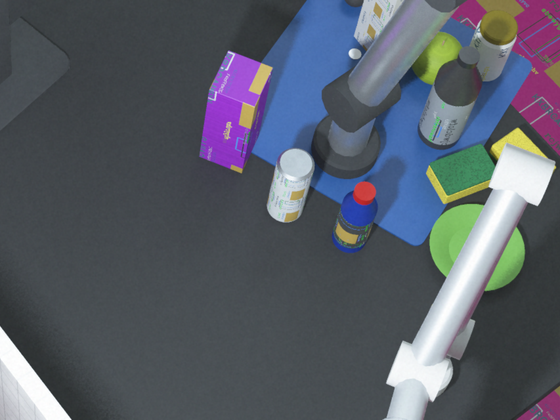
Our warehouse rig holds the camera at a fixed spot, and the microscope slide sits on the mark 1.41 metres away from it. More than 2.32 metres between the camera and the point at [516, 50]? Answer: Yep.
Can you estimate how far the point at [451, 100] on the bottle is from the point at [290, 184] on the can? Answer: 0.27 metres.
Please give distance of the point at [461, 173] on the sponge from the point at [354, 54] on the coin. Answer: 0.27 metres.
